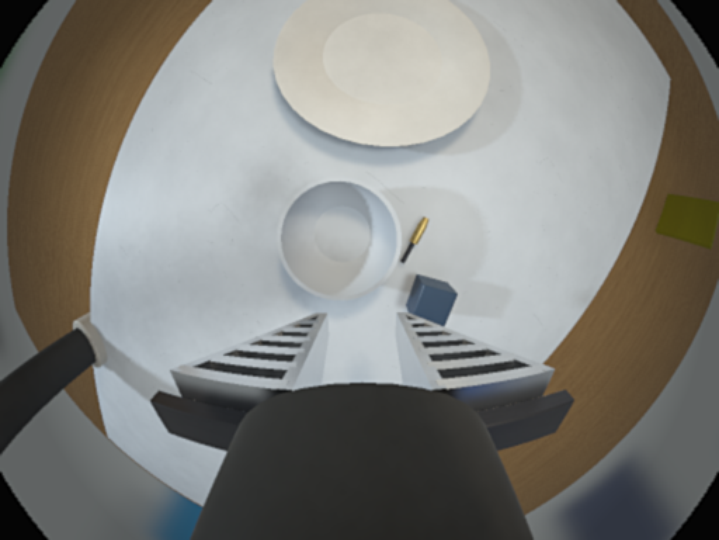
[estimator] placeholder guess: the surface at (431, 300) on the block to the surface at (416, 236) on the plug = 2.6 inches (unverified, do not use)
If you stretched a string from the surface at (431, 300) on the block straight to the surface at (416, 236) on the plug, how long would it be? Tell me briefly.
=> It's about 1.9 inches.
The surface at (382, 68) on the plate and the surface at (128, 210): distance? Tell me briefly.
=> Straight line: 11.4 inches.
